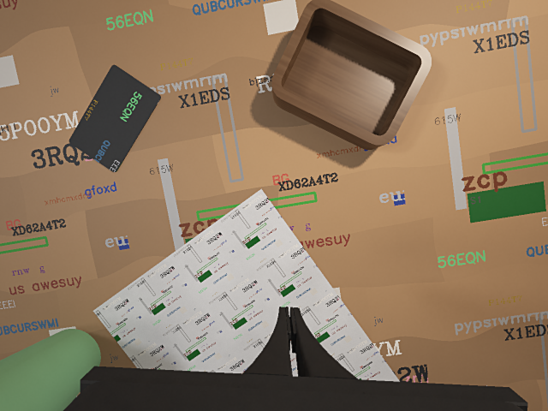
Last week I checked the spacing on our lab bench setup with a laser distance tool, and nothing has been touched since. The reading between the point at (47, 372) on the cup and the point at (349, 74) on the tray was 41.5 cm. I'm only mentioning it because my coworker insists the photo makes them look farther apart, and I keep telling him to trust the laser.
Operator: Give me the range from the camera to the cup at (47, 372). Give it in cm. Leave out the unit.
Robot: 22
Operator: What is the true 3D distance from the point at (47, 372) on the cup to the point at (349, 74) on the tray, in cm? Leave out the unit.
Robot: 41.5
